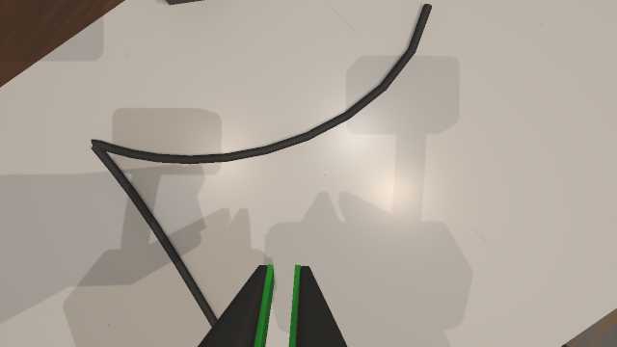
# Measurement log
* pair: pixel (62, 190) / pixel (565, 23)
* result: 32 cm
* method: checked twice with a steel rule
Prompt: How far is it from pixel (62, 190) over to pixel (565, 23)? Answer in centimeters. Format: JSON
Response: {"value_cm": 32}

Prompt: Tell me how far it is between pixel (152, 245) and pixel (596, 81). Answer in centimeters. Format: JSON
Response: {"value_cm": 29.5}

